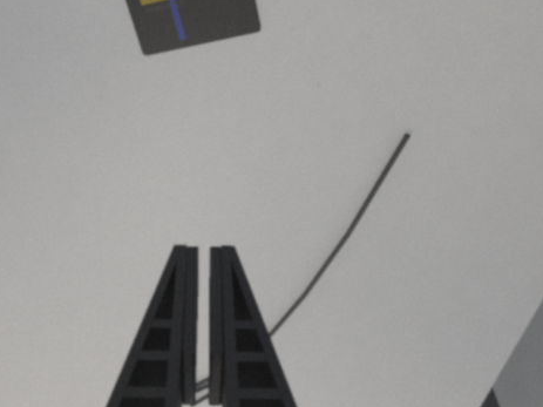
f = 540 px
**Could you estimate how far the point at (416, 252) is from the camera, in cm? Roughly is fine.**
It's about 48 cm away.

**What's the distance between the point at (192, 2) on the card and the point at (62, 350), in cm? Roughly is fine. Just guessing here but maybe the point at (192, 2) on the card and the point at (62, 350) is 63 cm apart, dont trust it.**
Roughly 40 cm in a straight line.

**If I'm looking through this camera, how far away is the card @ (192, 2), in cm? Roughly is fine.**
Approximately 36 cm.

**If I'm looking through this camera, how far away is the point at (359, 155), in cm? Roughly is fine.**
42 cm from the camera.

